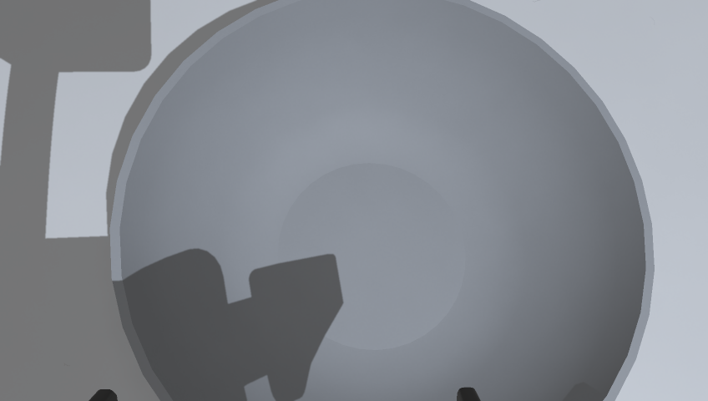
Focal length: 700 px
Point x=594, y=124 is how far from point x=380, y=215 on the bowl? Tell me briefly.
Straight line: 3.4 in.
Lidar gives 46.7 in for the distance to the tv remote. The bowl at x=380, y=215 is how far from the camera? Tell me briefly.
The bowl at x=380, y=215 sits about 11 in away.
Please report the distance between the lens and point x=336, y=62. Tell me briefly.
About 10.6 in.
